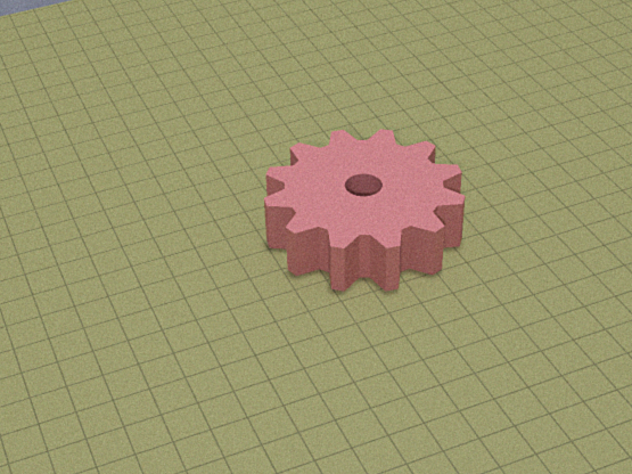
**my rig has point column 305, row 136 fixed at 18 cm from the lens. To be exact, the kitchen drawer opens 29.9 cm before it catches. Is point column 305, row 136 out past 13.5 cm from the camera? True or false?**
True.

